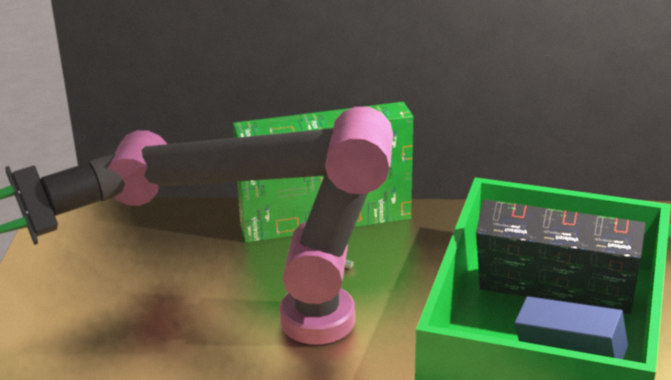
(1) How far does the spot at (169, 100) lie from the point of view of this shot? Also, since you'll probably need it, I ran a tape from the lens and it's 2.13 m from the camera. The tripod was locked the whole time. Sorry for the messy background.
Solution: 2.13 m
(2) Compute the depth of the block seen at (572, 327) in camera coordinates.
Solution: 1.38 m
